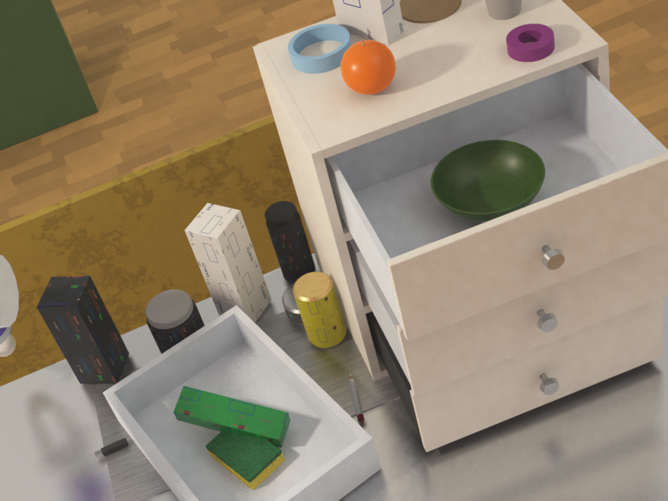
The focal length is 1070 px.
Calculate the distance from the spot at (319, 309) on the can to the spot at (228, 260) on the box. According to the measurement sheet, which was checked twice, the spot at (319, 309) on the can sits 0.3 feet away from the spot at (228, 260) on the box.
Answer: It comes to 0.3 feet.
